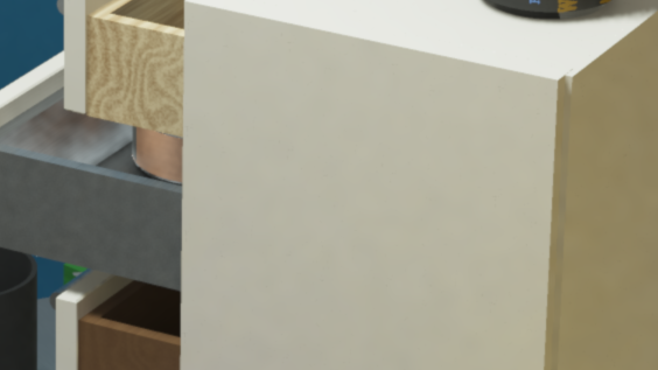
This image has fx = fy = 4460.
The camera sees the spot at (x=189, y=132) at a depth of 217 cm.
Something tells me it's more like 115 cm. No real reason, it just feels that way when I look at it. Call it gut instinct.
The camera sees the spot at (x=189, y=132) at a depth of 217 cm.
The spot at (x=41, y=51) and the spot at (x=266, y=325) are 64 cm apart.
